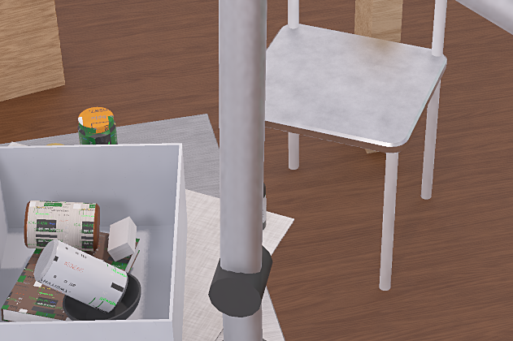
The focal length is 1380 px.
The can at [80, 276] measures 0.06 m across.
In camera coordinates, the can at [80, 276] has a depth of 1.96 m.
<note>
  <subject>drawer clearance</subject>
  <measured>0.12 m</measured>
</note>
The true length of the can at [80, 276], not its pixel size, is 0.13 m.
